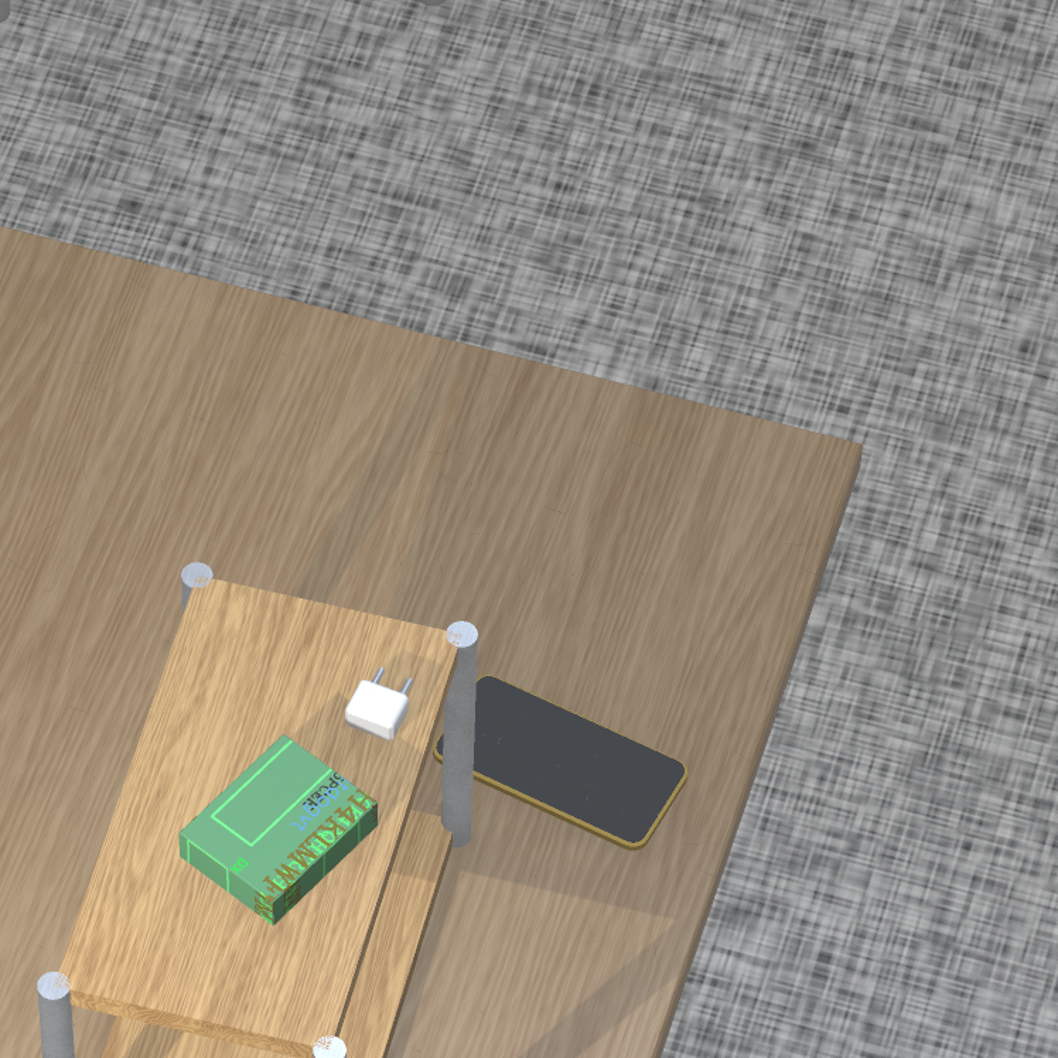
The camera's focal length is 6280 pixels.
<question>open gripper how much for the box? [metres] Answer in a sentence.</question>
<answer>The width across the box works out to 0.1 m.</answer>
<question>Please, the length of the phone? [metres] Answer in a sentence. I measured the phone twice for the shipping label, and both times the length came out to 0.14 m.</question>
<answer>The true length of the phone, not its pixel size, is 0.14 m.</answer>
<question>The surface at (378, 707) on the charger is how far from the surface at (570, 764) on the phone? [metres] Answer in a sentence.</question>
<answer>As the crow flies, the surface at (570, 764) on the phone to the surface at (378, 707) on the charger is 0.29 m.</answer>
